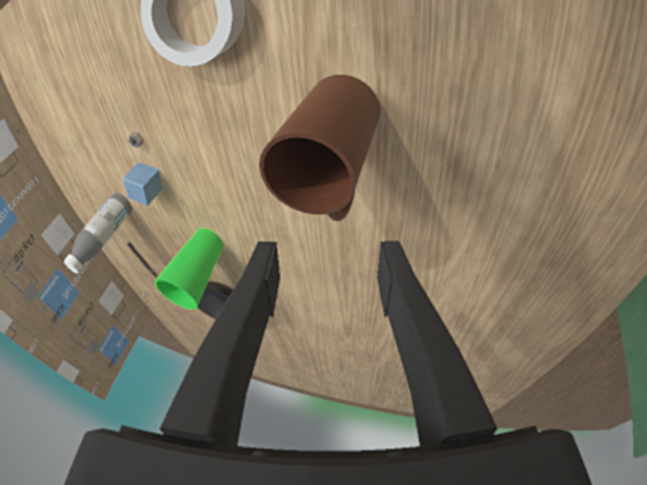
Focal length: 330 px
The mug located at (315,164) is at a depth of 27.8 centimetres.
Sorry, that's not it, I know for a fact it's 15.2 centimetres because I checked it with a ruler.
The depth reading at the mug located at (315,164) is 15.2 centimetres.
